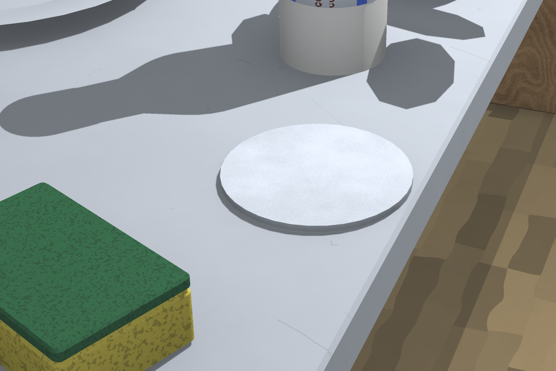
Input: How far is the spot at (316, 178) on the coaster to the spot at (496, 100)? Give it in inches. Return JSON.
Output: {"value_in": 61.4}
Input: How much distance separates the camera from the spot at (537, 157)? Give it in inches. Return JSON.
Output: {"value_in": 74.8}
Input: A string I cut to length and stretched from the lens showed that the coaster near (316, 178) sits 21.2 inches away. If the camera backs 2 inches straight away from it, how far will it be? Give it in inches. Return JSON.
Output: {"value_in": 23.2}
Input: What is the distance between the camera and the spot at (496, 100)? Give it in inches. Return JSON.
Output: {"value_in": 80.7}
